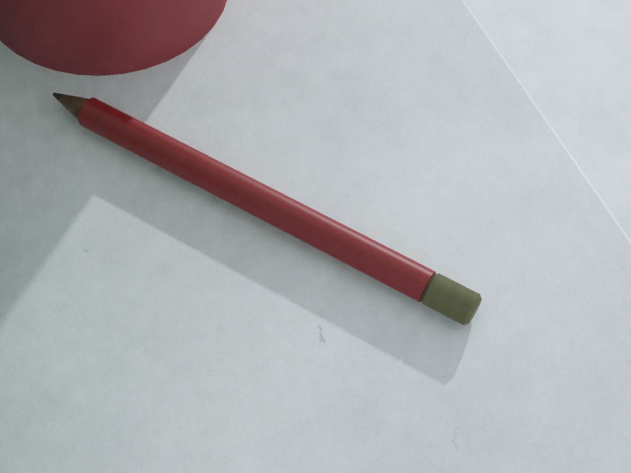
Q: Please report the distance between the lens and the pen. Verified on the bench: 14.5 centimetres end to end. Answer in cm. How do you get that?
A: Actual span = 14.5 cm (from the question)
Edges: (52, 94), (476, 311)
Span in the image = √((476 - 52)² + (311 - 94)²) = 476 px
Focal length ≈ 1100 px
Depth = focal length × actual span / span in the image = 1100 × 14.5 / 476 = 33.5 cm
